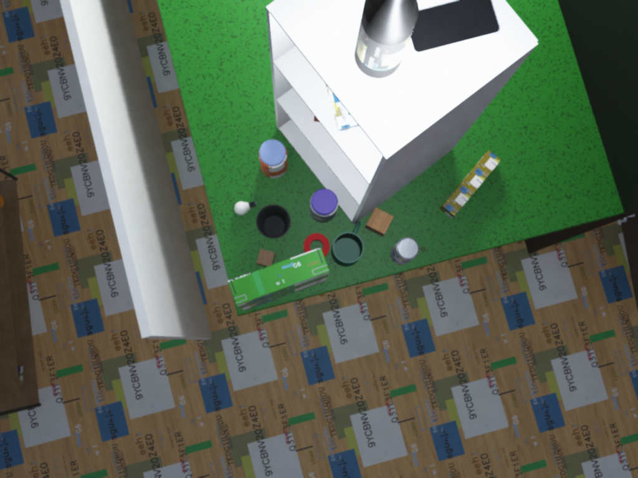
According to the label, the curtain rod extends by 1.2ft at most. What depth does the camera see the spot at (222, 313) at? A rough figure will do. 10ft
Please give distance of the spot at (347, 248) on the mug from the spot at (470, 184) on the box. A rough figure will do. 1ft
